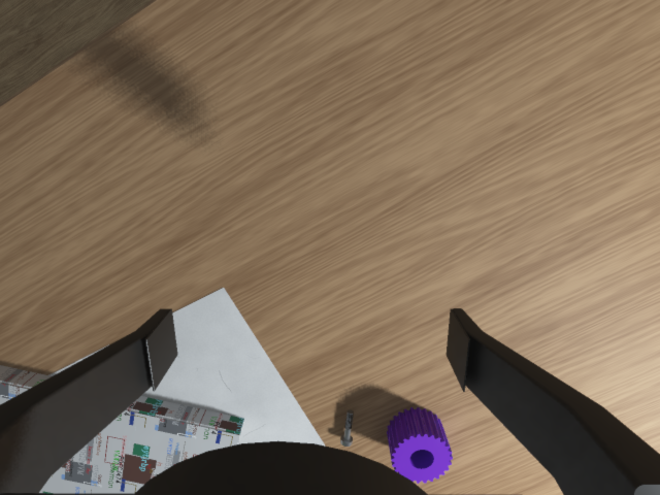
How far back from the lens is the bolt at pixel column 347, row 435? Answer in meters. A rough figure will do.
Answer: 0.26 m
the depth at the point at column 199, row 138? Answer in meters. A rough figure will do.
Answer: 0.21 m
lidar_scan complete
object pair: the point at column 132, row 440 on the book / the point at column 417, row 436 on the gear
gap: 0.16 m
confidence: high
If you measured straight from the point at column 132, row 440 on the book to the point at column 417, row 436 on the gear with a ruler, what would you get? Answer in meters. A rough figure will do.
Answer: 0.16 m
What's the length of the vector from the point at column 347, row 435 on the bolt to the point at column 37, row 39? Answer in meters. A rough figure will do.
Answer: 1.2 m
